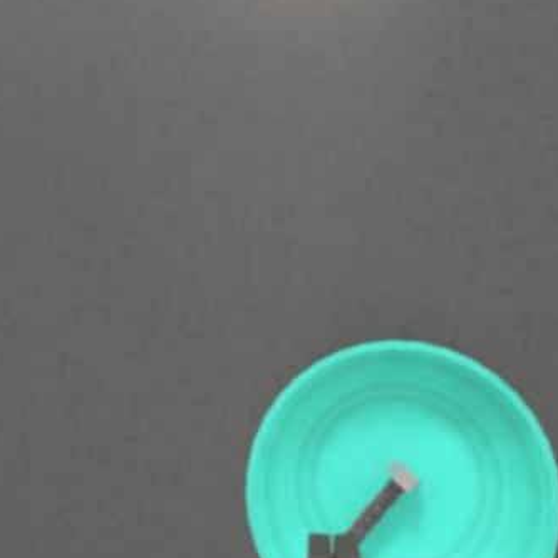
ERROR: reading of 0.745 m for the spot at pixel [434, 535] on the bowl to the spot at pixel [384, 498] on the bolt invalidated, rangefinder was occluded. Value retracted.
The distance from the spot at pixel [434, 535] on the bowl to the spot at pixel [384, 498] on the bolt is 0.028 m.
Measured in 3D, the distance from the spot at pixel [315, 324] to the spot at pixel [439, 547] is 0.103 m.
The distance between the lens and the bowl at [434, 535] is 0.214 m.
